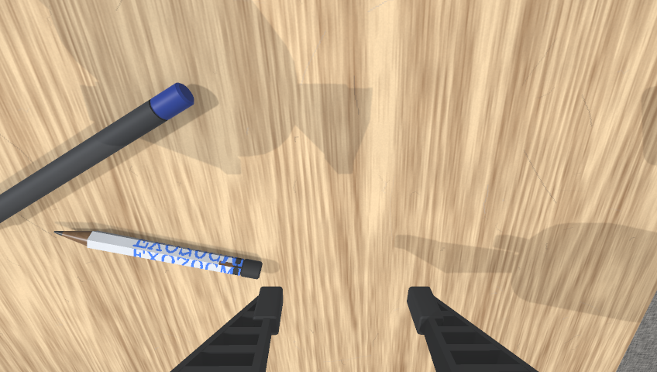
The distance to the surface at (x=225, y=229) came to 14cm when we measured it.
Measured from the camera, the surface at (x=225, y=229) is 14cm away.
